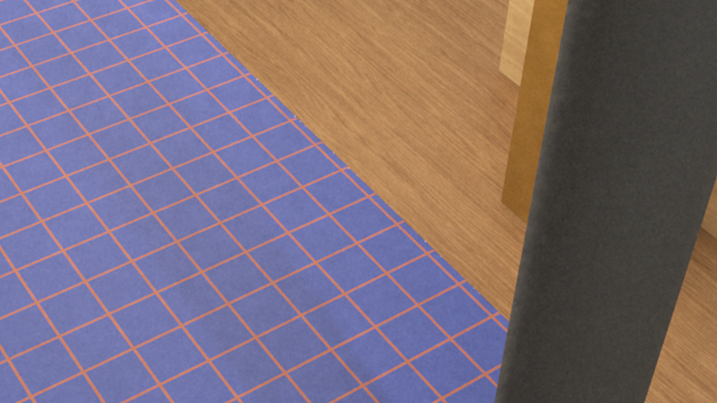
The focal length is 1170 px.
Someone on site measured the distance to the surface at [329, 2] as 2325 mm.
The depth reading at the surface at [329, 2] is 2325 mm.
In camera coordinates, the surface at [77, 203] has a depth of 801 mm.
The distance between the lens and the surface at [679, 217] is 346 mm.
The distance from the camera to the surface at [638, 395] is 407 mm.
